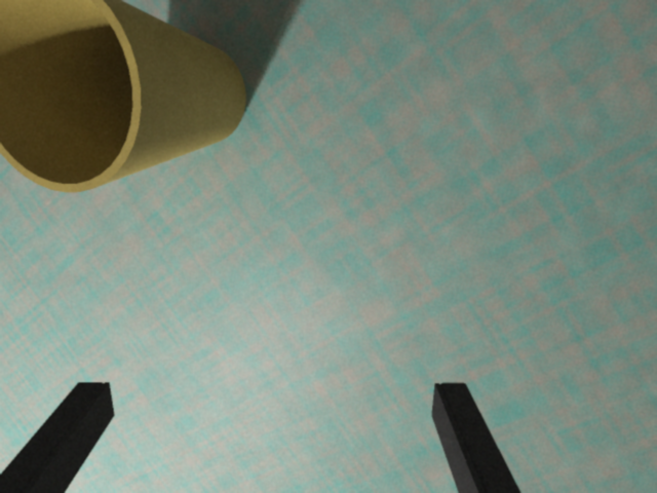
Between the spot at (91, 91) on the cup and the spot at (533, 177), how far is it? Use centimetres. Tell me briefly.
~19.9 cm
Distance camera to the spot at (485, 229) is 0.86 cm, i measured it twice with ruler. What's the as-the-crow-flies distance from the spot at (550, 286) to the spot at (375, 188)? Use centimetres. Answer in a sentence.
It comes to 9.5 cm.
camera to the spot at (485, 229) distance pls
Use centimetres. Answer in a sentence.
I think there's been a mix-up: it looks like 21.7 cm, not 0.86 cm.
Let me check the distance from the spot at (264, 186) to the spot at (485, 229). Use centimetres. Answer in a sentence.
That's roughly 11.4 cm.
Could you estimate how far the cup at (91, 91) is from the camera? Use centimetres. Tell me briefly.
Roughly 20.3 cm.
